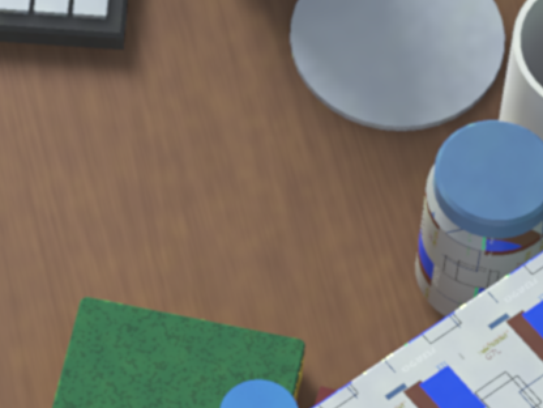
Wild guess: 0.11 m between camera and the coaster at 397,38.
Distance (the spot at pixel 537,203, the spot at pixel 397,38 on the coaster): 0.18 m.
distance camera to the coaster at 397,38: 1.98 m.
